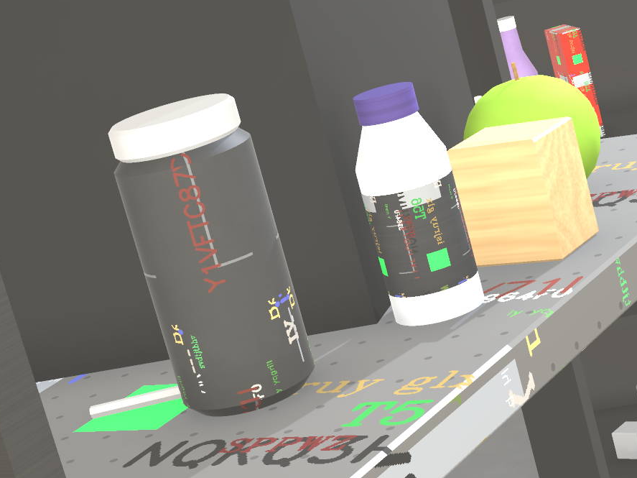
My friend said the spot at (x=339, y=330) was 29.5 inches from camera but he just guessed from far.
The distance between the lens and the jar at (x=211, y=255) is 32.1 inches.
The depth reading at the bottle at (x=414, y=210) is 34.7 inches.
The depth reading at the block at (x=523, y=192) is 36.9 inches.
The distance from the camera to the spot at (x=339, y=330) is 36.5 inches.
